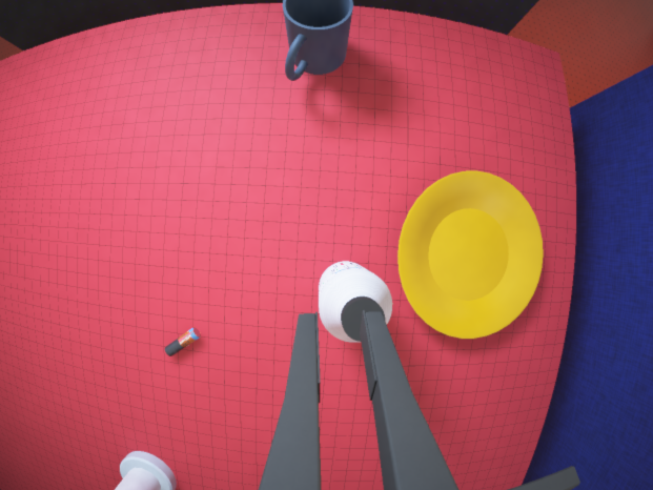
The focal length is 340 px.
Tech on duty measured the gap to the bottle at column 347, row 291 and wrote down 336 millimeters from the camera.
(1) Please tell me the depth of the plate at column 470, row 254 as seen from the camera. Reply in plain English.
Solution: 509 millimeters.
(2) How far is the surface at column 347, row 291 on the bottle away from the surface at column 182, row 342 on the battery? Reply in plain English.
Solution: It comes to 311 millimeters.
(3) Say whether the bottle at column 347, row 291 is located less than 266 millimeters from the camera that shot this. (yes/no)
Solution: No
